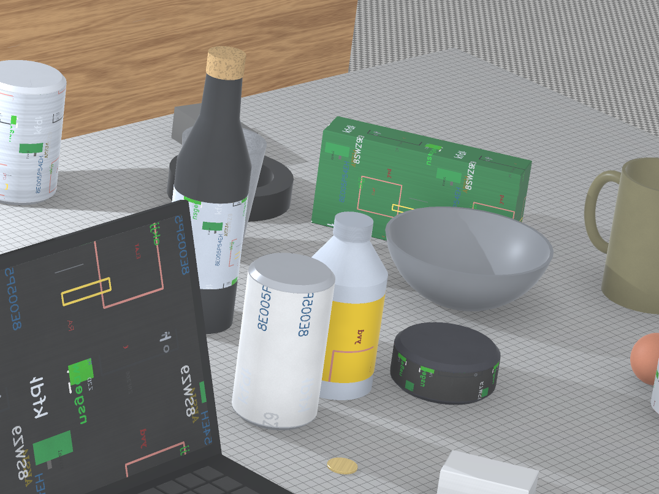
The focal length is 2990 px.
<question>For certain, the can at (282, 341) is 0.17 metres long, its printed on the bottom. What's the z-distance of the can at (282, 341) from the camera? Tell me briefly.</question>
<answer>2.83 metres from the camera.</answer>
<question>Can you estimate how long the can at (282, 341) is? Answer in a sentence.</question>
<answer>You said it's 0.17 metres.</answer>
